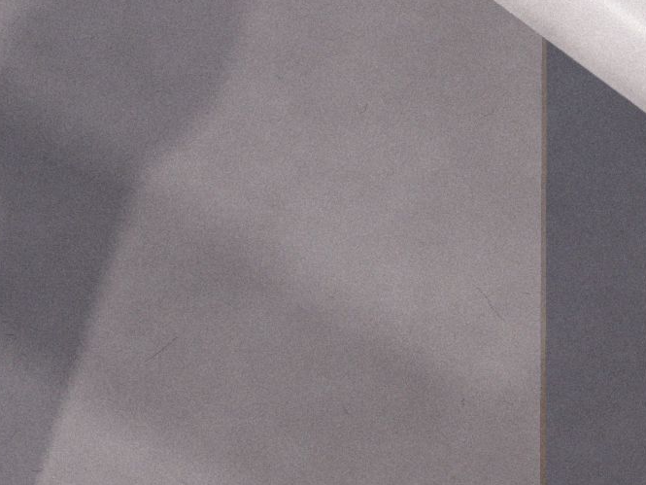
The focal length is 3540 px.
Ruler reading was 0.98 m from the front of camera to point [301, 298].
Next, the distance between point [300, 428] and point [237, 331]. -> Straight line: 0.04 m.
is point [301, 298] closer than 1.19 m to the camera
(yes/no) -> yes
